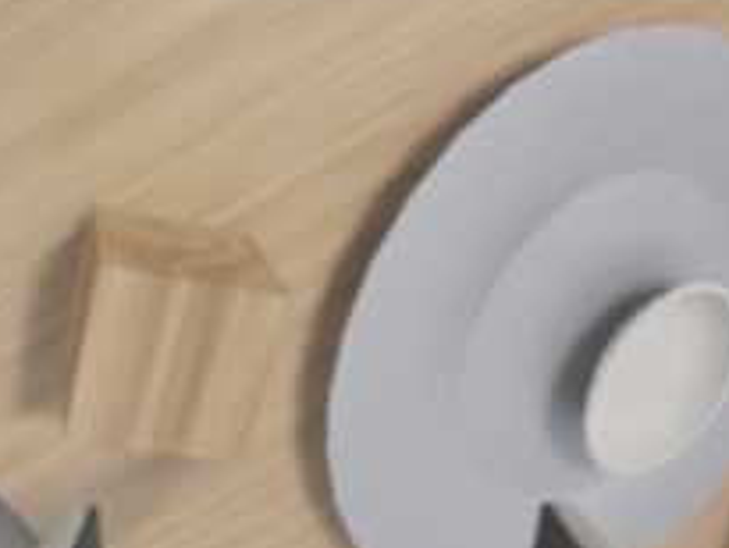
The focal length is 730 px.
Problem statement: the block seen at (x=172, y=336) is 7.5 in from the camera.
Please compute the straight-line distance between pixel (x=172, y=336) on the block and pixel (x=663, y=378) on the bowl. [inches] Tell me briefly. I get 10.2 in.
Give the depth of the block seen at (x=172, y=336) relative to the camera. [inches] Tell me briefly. 7.5 in from the camera.
